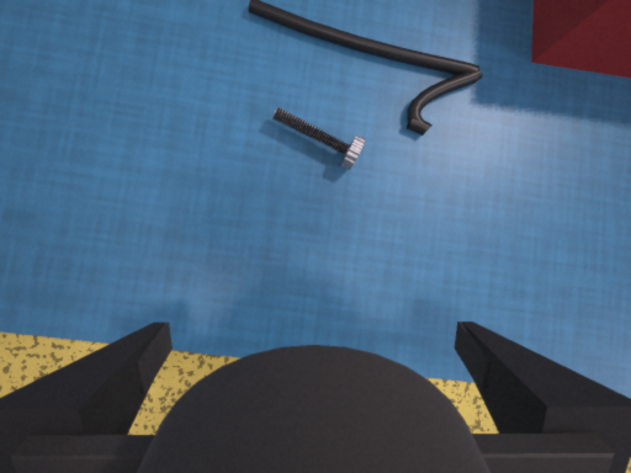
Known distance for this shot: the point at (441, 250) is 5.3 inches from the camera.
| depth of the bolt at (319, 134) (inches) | 5 |
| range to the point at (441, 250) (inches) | 5.3 |
